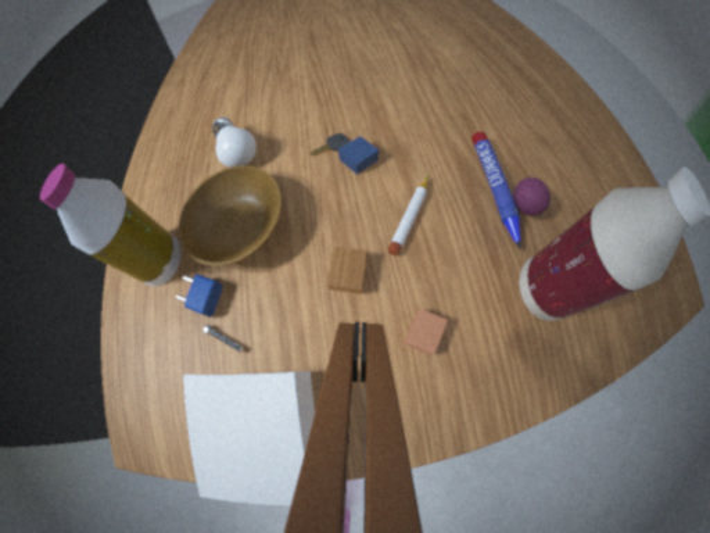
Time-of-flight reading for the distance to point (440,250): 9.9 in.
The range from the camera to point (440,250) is 9.9 in.
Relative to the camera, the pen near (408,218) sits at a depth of 9.9 in.
